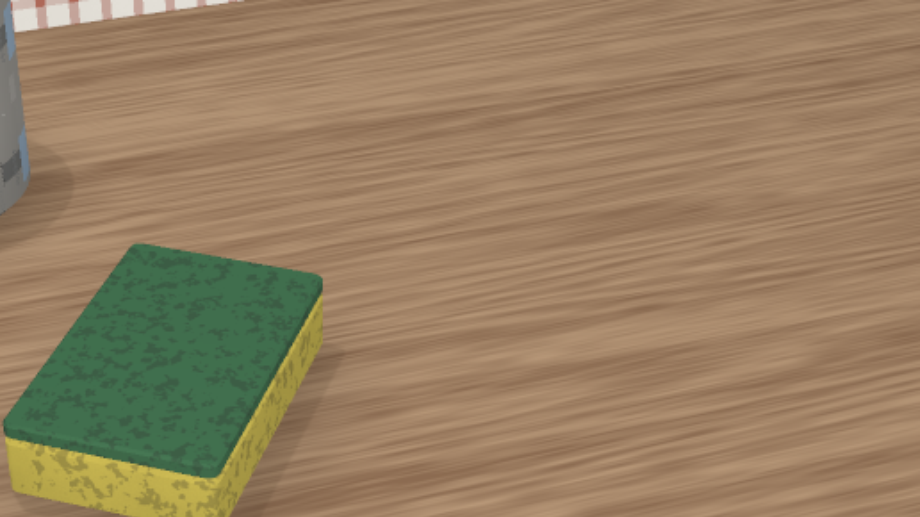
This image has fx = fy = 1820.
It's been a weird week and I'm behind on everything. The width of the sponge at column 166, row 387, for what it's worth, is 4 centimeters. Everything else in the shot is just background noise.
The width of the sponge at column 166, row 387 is 4 centimeters.
